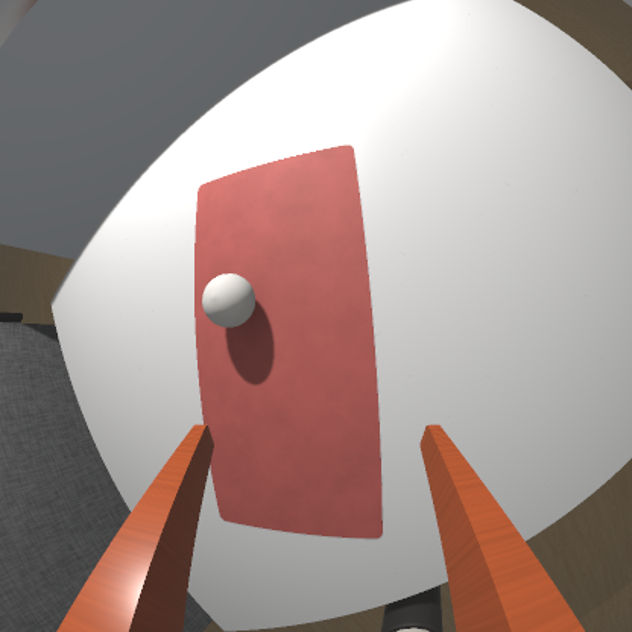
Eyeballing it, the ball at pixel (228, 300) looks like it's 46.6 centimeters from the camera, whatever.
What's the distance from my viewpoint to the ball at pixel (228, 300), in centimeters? 29.6 cm
